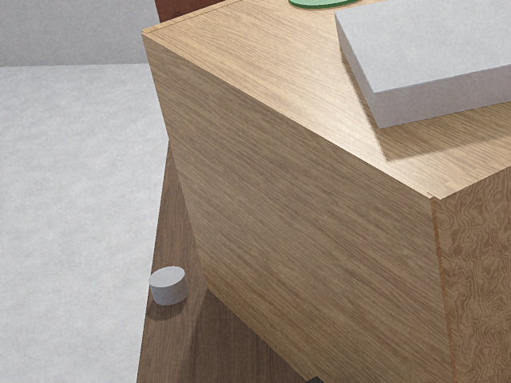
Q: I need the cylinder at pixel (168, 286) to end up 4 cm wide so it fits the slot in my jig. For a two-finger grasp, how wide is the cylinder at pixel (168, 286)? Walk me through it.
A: Depth ~ 125.7 cm
Edge pixels: (152, 290), (186, 280)
Apparent size = sqrt((186 - 152)**2 + (290 - 280)**2) = 35 px
Focal length ~ 1060 px
True size = depth * apparent size / focal length = 125.7 * 35 / 1060 = 4.2 cm
